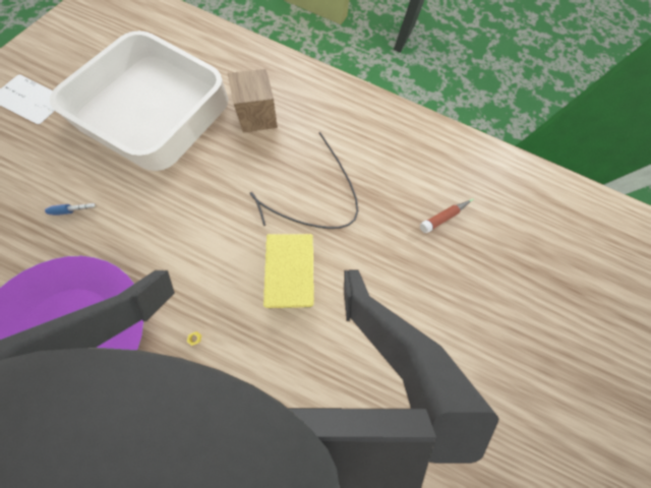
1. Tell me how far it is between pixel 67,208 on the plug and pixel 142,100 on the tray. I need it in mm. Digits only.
189
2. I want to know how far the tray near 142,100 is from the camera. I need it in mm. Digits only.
364
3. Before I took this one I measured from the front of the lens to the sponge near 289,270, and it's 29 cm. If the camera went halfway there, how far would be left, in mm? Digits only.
145
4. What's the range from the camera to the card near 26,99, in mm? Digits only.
354
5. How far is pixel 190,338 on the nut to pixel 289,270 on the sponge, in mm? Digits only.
137
